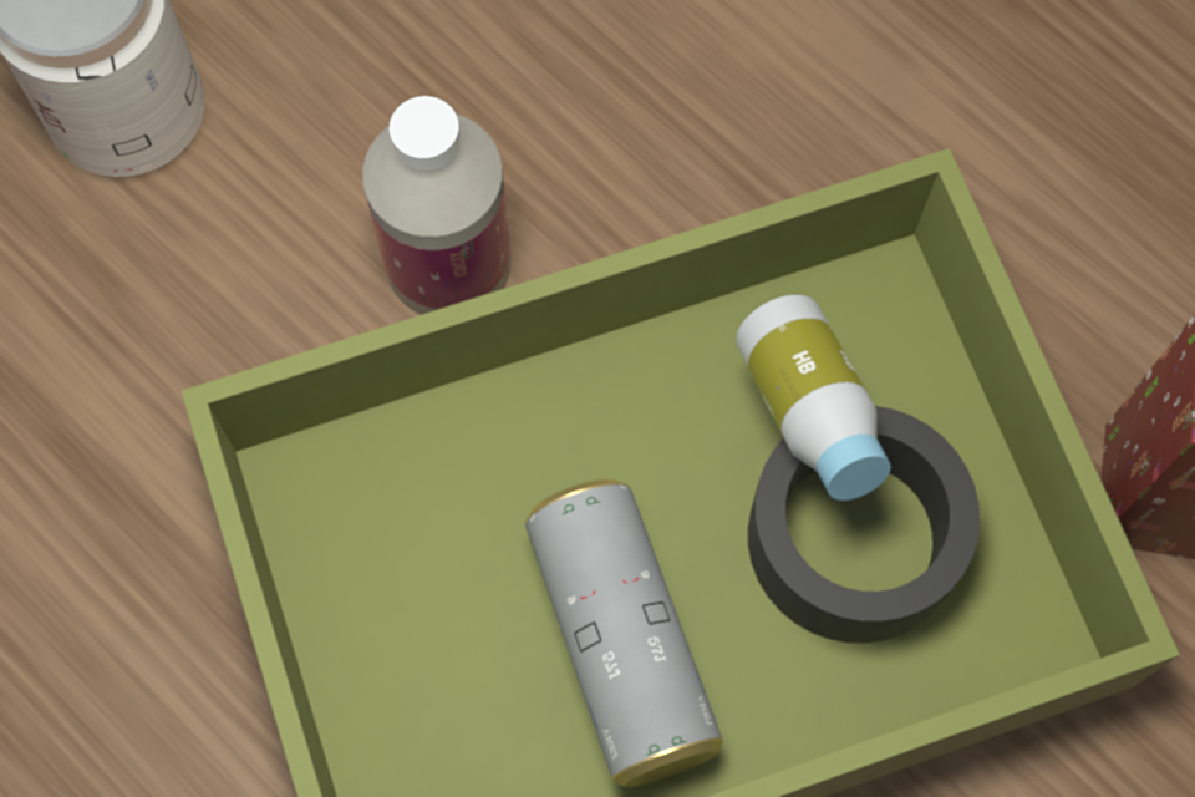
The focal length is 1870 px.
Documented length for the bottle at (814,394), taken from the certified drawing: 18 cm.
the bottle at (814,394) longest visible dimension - 18 cm
